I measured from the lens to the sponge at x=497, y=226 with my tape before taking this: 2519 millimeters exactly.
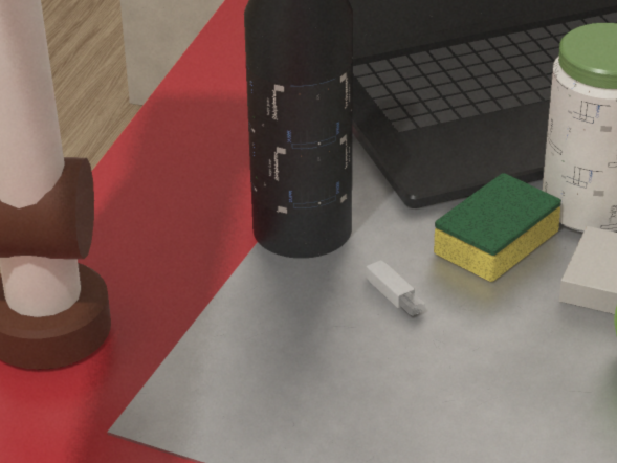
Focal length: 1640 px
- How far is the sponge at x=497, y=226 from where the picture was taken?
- 2519 millimeters
